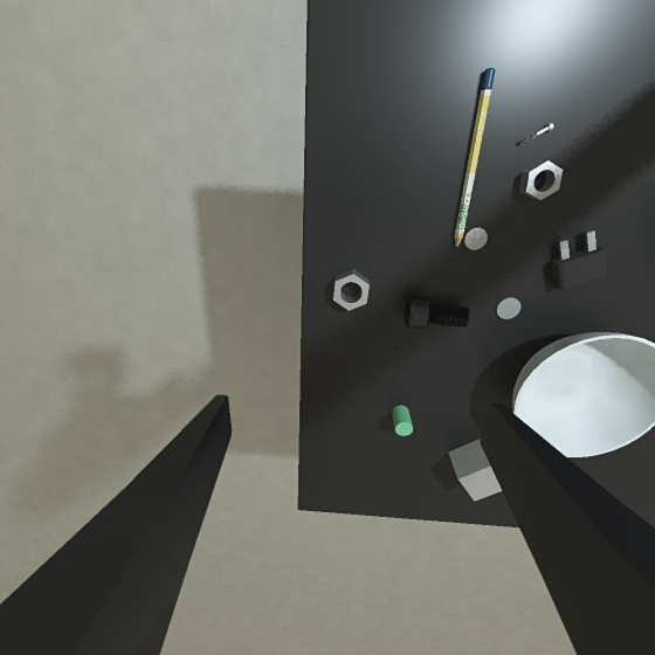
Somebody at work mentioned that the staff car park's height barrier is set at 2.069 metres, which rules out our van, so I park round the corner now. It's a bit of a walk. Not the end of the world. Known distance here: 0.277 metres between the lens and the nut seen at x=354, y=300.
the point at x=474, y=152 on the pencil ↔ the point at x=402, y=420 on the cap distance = 0.218 metres
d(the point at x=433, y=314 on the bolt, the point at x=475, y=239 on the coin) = 0.064 metres
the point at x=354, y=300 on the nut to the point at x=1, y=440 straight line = 1.479 metres
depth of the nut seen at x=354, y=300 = 0.277 metres
